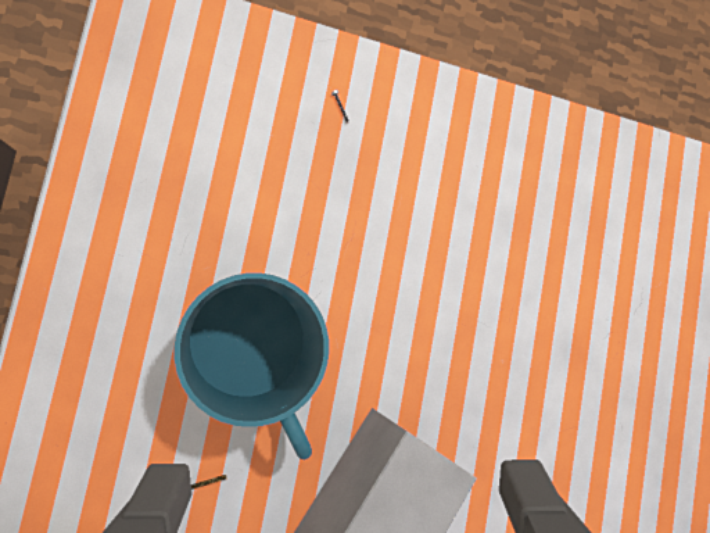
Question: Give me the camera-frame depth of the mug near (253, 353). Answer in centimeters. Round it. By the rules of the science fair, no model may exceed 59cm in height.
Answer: Around 39cm

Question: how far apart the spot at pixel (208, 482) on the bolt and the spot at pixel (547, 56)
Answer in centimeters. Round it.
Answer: Around 142cm

